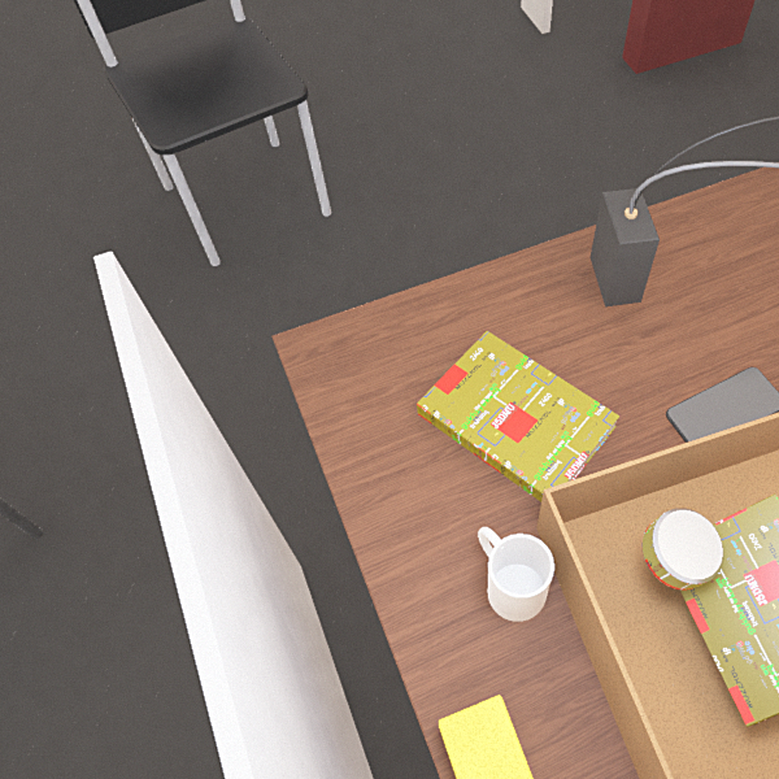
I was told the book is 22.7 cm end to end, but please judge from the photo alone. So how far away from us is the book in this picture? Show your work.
Real size: about 22.6 cm
Opposite edges: (451, 367), (586, 463)
Apparent size = sqrt((586 - 451)^2 + (463 - 367)^2) = 166 px
Focal length: about 770 px
Depth = focal length * real size / apparent size = 770 * 22.6 / 166 = 104.8 cm
